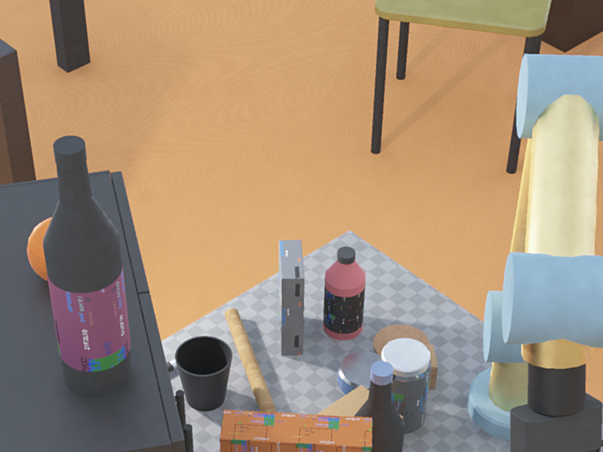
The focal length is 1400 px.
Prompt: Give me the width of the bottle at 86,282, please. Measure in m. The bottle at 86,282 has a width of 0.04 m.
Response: 0.04 m.

